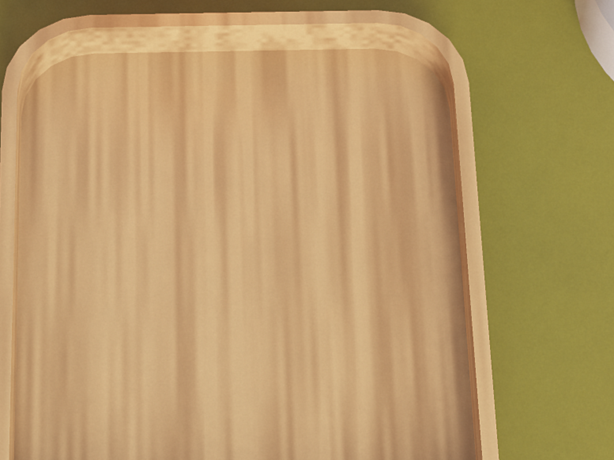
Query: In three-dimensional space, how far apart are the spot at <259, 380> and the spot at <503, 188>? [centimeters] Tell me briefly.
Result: Roughly 6.6cm.
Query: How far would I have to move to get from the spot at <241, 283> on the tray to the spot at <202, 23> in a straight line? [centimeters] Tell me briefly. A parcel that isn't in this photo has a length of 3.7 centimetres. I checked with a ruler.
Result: ~5.5cm
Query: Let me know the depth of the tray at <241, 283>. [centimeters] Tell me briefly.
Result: The camera is 44.6cm from the tray at <241, 283>.
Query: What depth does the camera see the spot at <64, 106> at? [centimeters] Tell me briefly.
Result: Roughly 46.2cm.
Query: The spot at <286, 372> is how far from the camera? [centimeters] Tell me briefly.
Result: Roughly 43.7cm.
